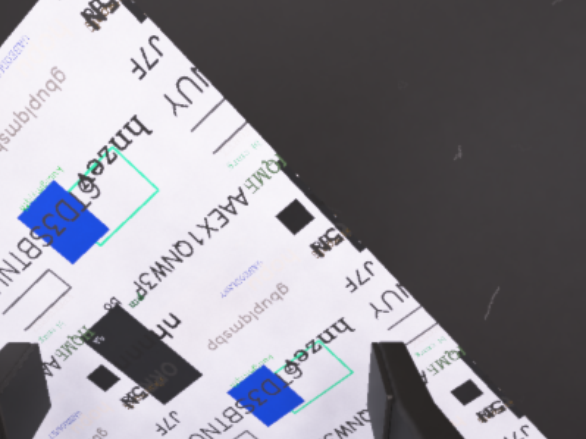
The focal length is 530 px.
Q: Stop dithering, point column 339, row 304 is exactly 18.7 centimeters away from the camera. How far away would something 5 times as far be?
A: 93.5 centimeters
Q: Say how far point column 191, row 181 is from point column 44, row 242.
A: 5.6 centimeters
